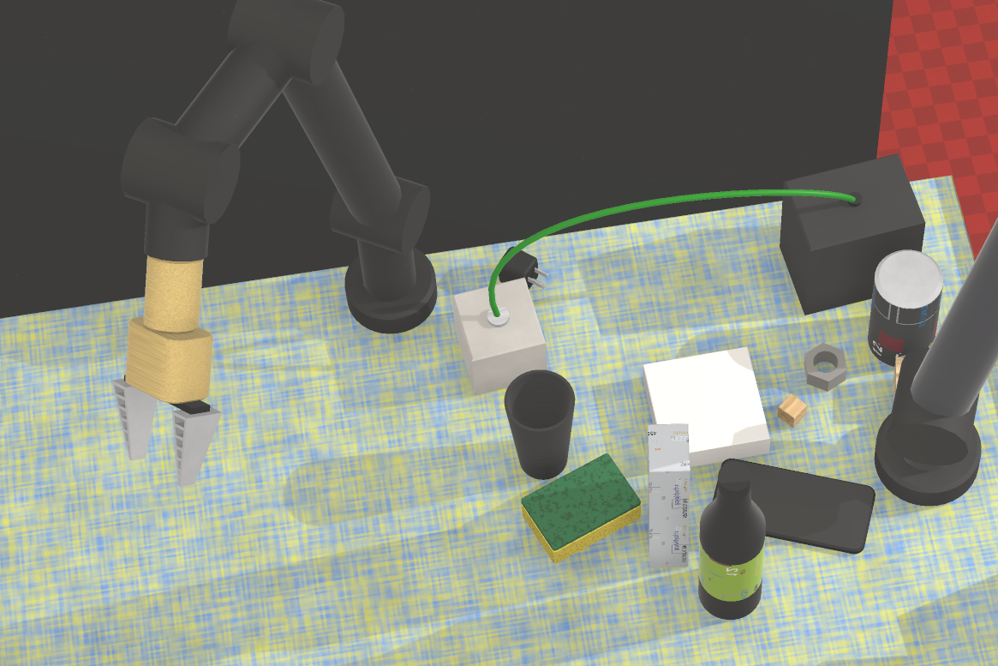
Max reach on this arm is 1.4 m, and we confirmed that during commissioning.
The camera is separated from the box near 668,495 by 2.88 m.
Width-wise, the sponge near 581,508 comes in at 0.07 m.
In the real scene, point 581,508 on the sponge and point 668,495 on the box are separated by 0.15 m, point to point.
